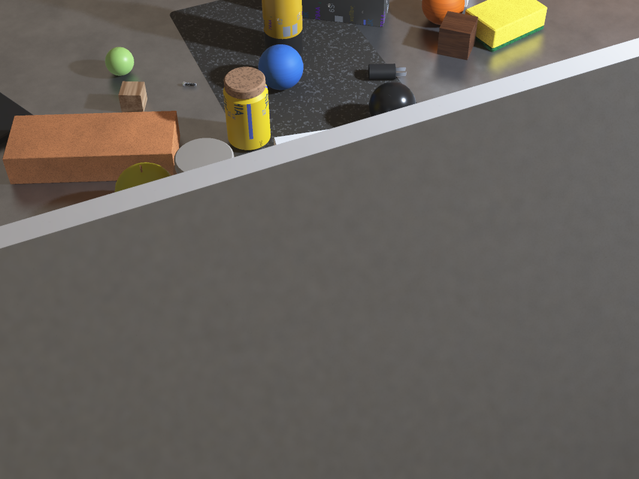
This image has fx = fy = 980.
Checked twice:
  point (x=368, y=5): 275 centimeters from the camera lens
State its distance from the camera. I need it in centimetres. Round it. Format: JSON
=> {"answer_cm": 275}
